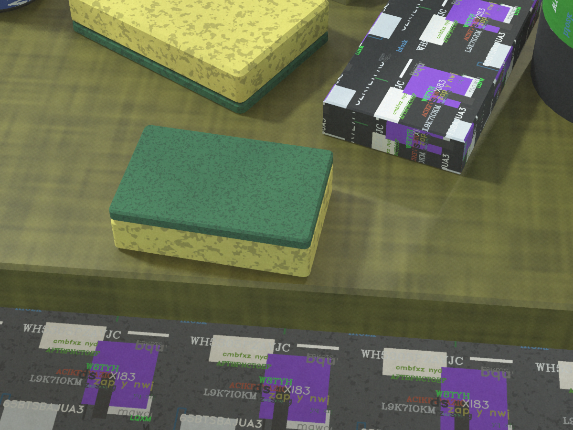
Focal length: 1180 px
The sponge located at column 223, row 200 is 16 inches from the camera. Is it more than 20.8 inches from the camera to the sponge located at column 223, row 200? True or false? false
